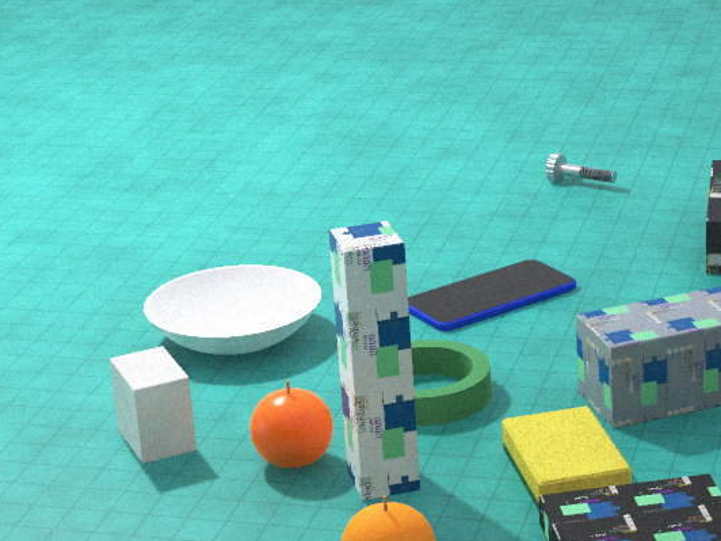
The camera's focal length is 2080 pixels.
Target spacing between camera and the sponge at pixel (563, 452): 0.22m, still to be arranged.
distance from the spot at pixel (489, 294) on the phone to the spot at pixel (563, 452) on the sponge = 0.32m.
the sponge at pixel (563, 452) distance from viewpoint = 1.46m.
